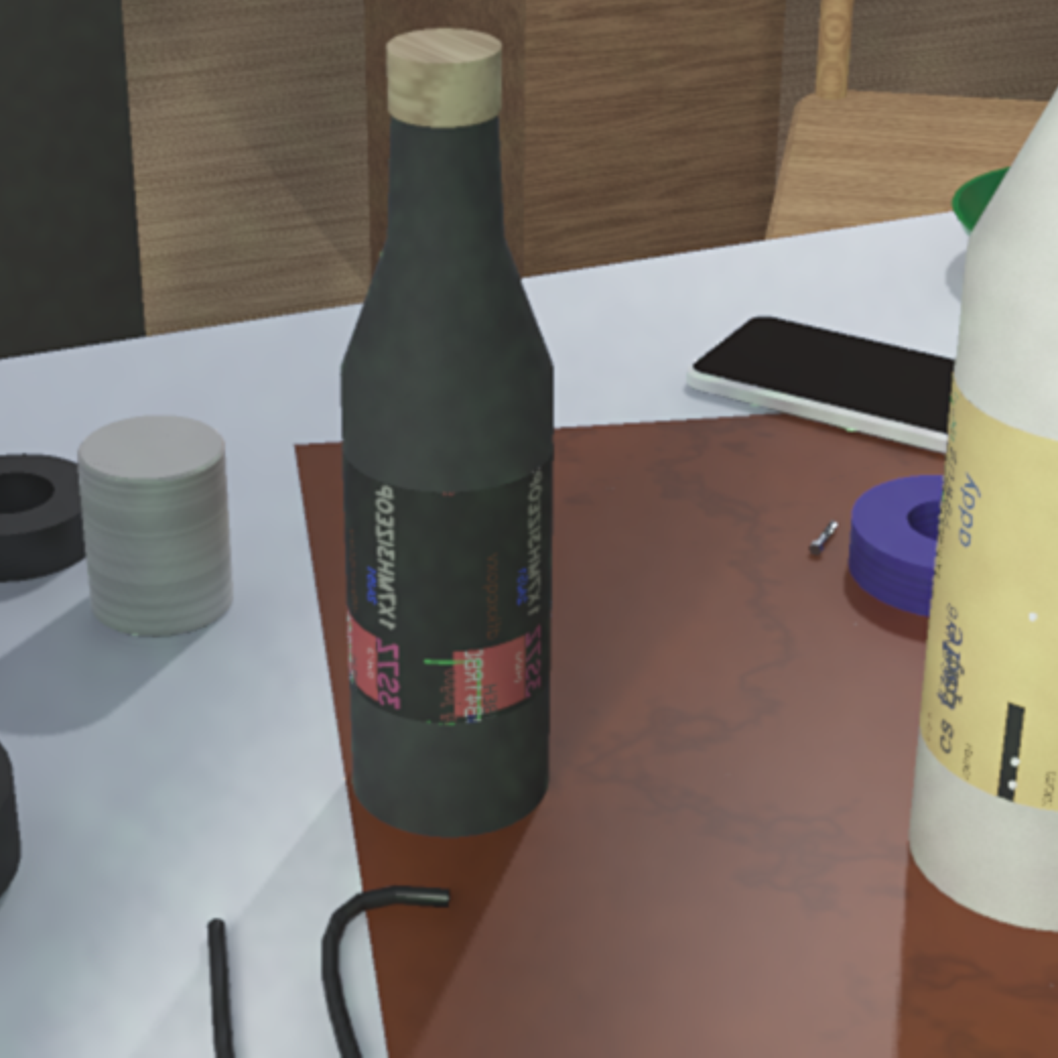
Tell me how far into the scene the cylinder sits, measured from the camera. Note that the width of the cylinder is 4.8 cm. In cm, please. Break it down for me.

Real span ≈ 4.8 cm (your figure)
Edges: (85, 531), (229, 520)
Span in the image = √((229 − 85)² + (531 − 520)²) = 144 px
Focal length ≈ 2350 px
Depth = focal length × real span / span in the image = 2350 × 4.8 / 144 = 78.3 cm
